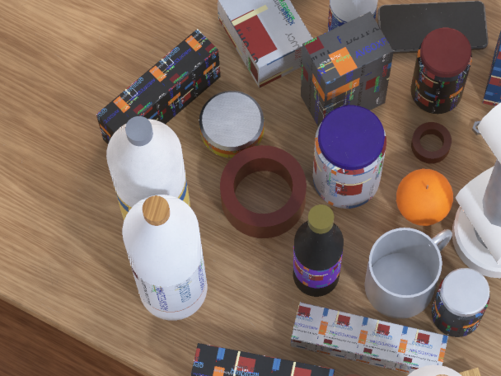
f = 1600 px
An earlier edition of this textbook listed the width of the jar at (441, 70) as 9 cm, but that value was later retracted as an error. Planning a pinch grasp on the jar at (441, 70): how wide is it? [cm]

Somewhere near 7 cm.

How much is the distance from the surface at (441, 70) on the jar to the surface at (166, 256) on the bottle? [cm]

Estimated: 45 cm.

